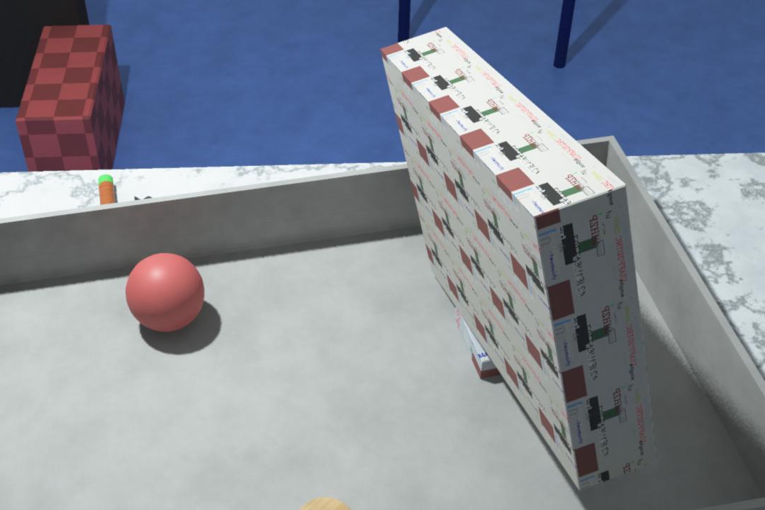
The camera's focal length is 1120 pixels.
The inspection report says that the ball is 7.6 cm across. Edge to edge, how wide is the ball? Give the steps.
Physical span = 7.6 cm, as given
So the width is 7.6 cm.
